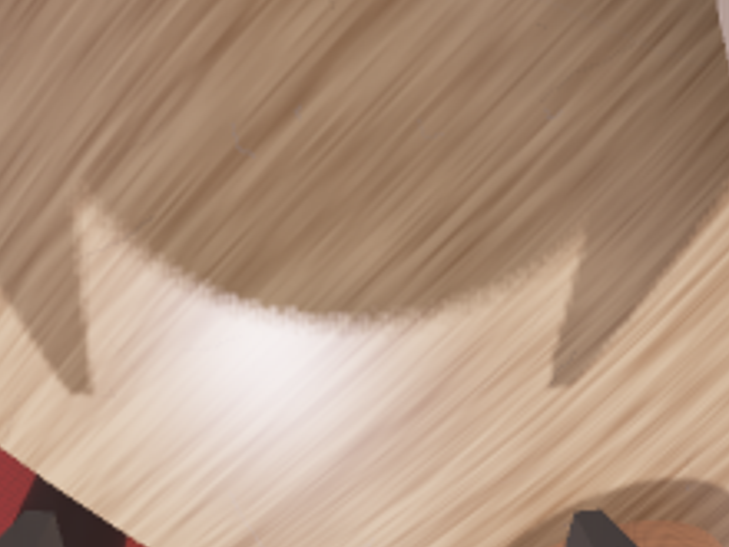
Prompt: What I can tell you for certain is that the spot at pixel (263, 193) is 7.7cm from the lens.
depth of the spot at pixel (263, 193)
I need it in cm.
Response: 7.7cm

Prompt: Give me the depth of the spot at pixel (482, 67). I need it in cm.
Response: Roughly 7.3cm

